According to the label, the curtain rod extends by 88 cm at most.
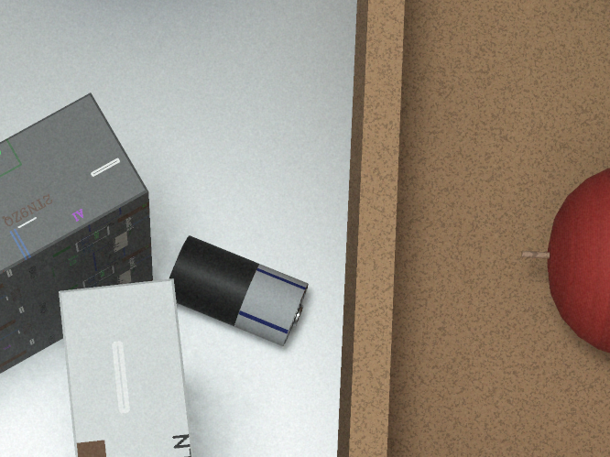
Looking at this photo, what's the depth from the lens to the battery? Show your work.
True size: about 2.5 cm
Edges: (224, 322), (249, 260)
Apparent size = sqrt((249 - 224)^2 + (322 - 260)^2) = 67 px
Focal length: about 2530 px
Distance = focal length * true size / apparent size = 2530 * 2.5 / 67 = 94.4 cm
